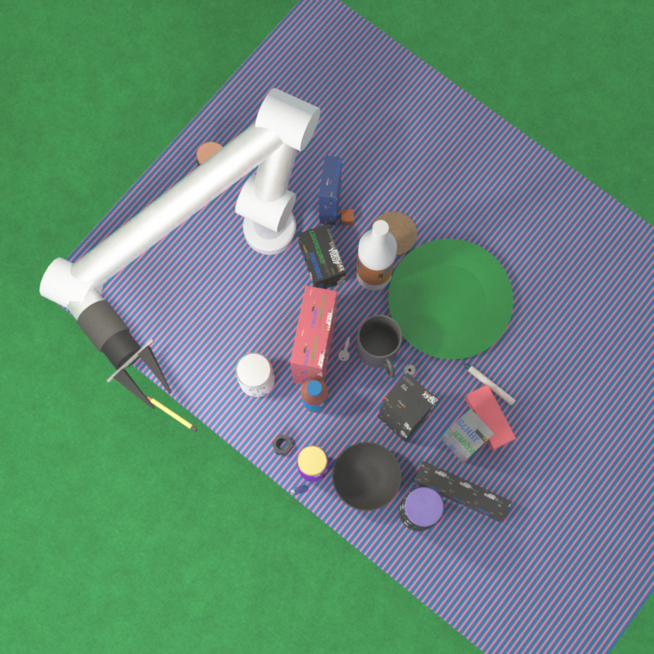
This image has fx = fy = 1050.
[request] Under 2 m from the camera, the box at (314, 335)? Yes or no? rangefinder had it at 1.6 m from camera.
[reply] yes
